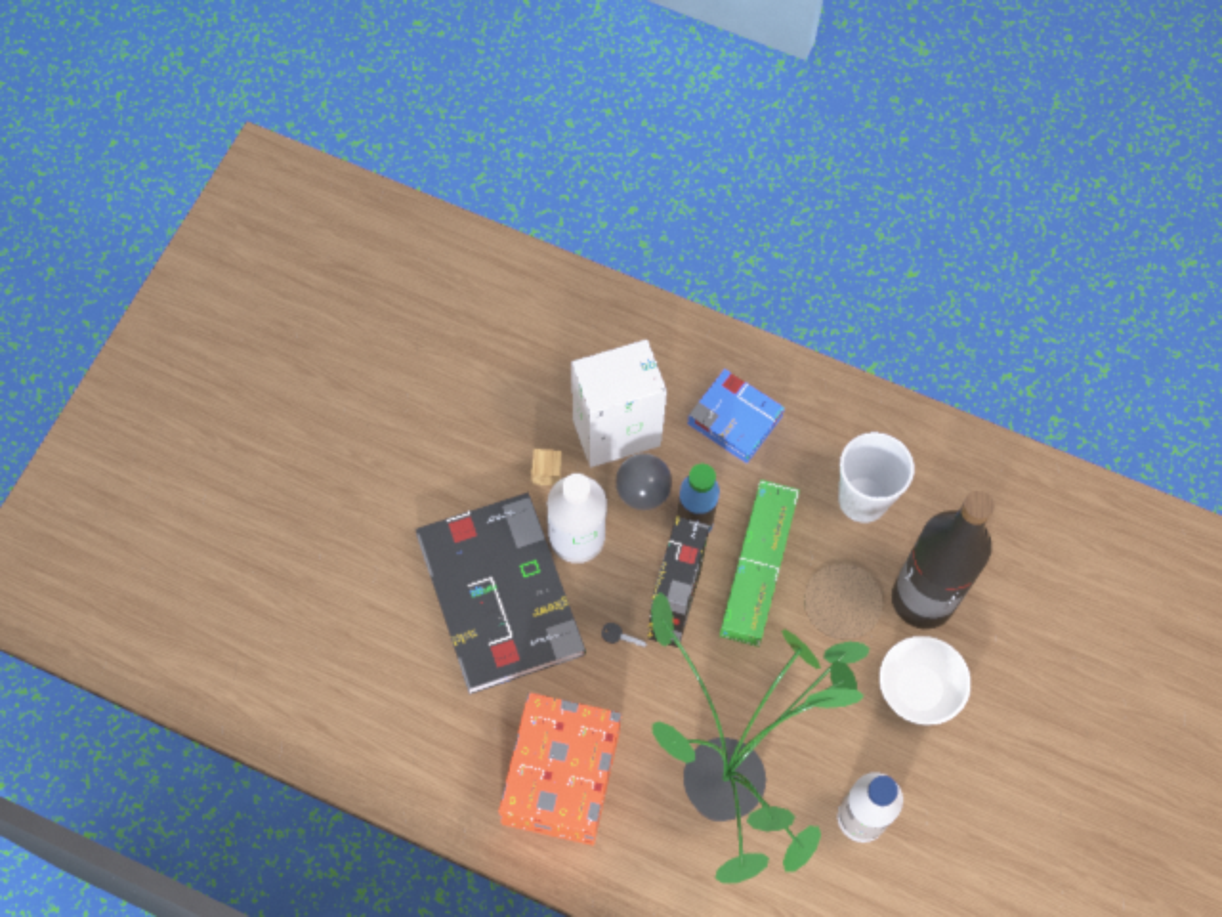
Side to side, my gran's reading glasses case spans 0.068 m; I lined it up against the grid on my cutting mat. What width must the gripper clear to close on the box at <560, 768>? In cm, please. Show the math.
Depth ≈ 180.3 cm
Endpoints: (513, 757), (608, 779)
Apparent span = √((608 - 513)² + (779 - 757)²) = 98 px
Focal length ≈ 1690 px
Physical span = depth × apparent span / focal length = 180.3 × 98 / 1690 = 10.5 cm
